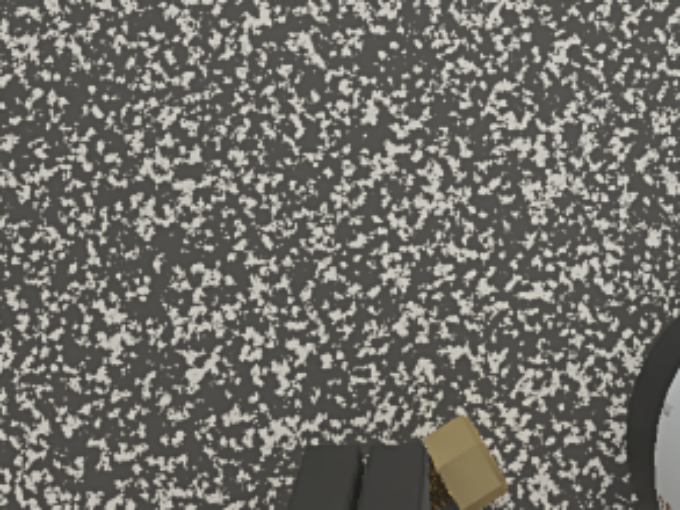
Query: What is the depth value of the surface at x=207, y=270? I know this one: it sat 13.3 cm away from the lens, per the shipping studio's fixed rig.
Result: 13.3 cm
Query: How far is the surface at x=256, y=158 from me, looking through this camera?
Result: 13.2 cm
